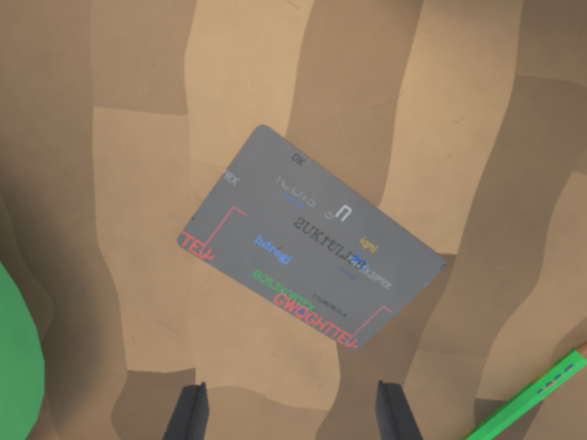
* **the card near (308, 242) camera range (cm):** 14.5
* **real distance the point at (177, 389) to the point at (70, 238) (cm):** 7.9
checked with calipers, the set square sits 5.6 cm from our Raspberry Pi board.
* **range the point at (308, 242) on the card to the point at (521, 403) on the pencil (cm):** 12
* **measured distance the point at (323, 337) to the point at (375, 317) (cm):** 2.3
